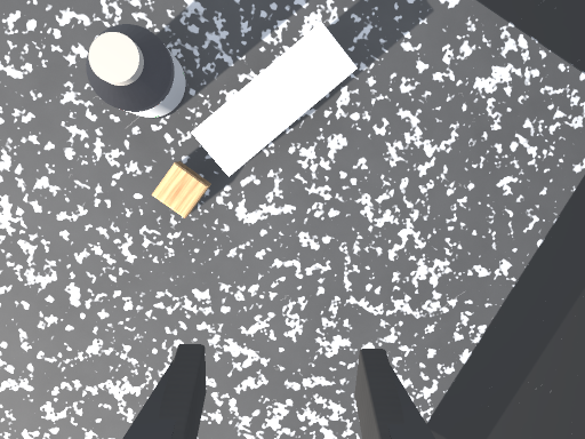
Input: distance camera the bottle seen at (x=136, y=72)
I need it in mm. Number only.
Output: 317
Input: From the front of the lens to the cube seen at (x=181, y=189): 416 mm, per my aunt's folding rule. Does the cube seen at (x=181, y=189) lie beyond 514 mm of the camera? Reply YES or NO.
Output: NO.
